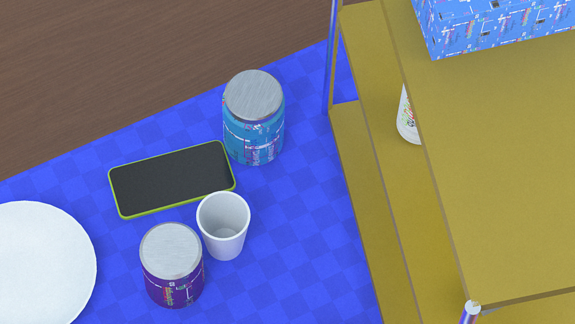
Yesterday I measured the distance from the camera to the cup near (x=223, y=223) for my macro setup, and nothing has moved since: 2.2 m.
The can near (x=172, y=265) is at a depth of 2.05 m.
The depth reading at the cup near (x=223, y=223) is 2.2 m.
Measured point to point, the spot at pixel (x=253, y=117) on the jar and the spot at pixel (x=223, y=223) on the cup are 0.18 m apart.
